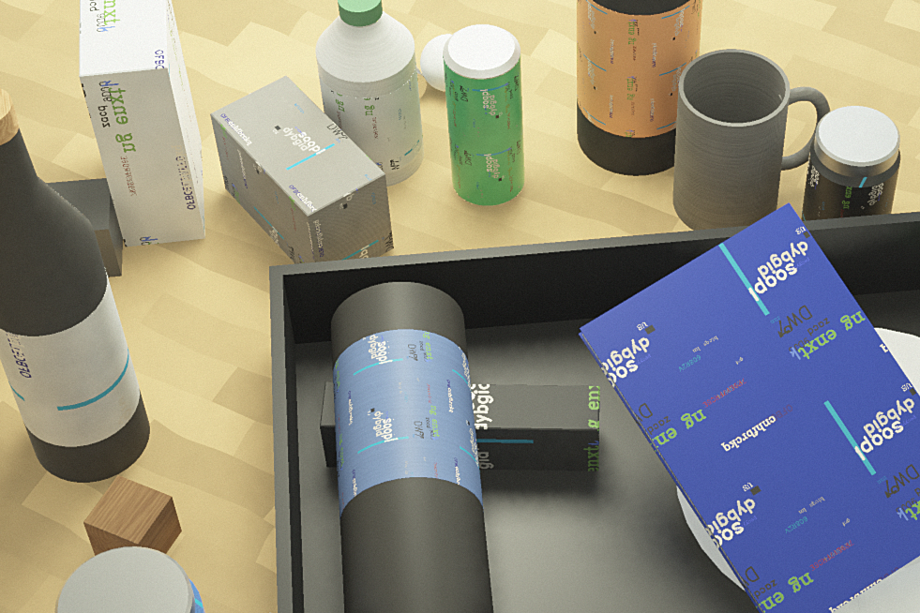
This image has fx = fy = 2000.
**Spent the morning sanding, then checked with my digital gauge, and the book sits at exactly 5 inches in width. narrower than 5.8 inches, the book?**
yes

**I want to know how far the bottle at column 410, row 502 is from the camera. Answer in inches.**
37.2 inches

